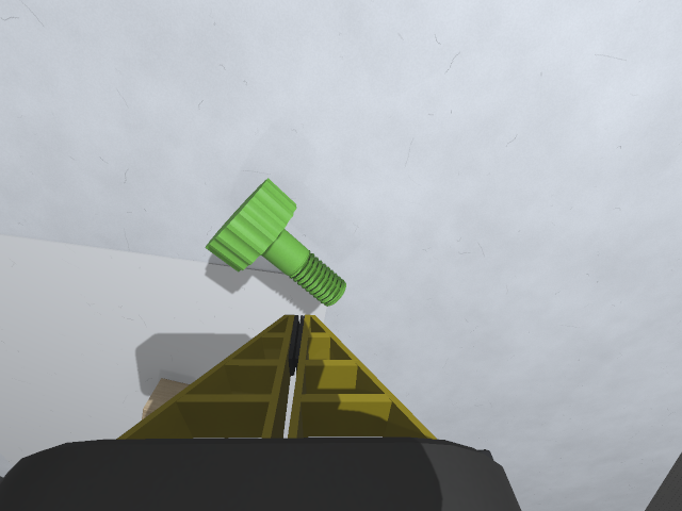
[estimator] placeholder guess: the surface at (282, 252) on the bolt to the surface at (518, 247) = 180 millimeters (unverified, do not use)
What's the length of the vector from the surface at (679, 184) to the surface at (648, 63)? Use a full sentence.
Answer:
The distance from the surface at (679, 184) to the surface at (648, 63) is 78 millimeters.
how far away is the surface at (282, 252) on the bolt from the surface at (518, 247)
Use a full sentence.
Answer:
Taking depth into account, the surface at (282, 252) on the bolt and the surface at (518, 247) are 152 millimeters apart.
